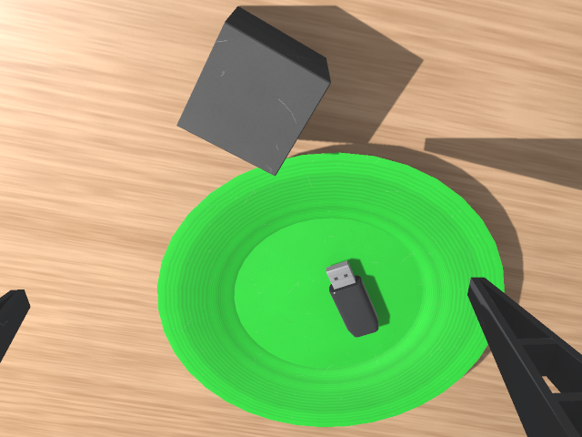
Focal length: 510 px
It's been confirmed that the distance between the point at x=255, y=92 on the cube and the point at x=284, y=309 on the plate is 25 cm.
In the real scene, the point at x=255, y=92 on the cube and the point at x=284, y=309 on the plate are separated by 25 cm, point to point.
